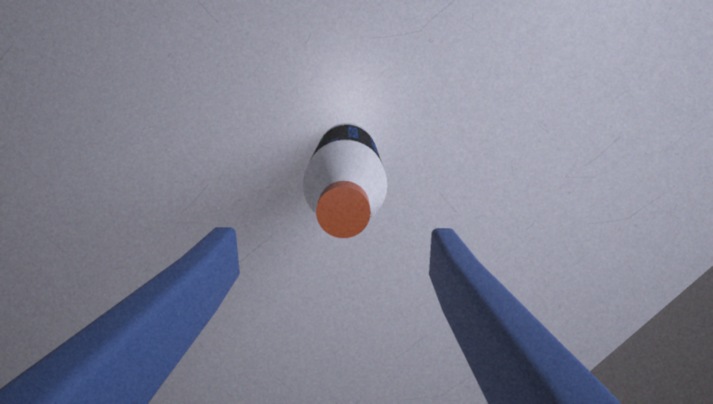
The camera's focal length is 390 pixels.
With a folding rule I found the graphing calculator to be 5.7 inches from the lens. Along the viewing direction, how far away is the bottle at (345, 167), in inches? The camera is separated from the bottle at (345, 167) by 9.5 inches.
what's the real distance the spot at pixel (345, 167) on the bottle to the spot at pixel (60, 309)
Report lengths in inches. The Euclidean distance from the spot at pixel (345, 167) on the bottle to the spot at pixel (60, 309) measures 16 inches.
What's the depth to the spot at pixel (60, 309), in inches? In camera coordinates, the spot at pixel (60, 309) has a depth of 17.3 inches.
